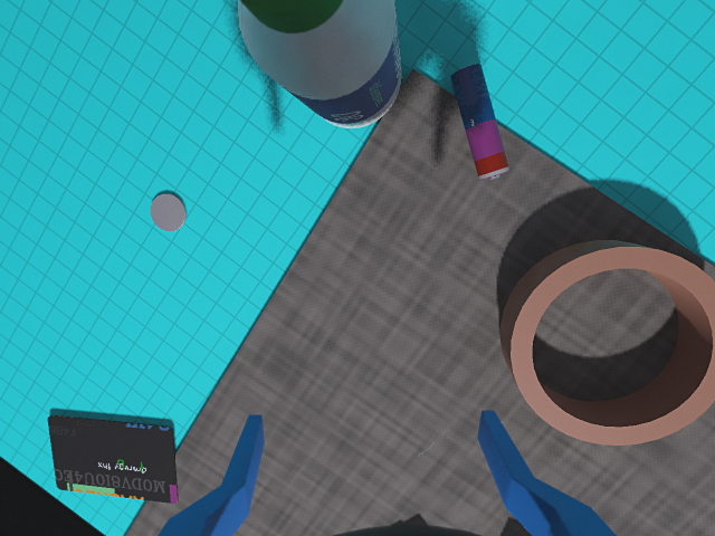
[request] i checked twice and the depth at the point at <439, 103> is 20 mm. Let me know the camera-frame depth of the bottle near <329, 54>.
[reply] 12 cm
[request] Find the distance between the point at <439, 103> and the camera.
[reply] I think there's been a mix-up: it looks like 20 cm, not 20 mm.
